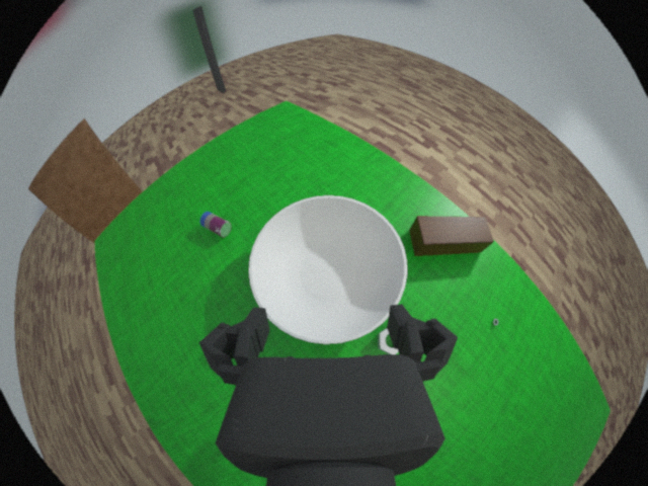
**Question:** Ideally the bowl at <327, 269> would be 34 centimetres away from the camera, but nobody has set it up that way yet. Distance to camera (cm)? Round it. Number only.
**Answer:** 29

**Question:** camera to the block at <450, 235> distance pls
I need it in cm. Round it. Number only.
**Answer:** 27

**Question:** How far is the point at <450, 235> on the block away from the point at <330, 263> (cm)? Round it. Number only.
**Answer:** 17

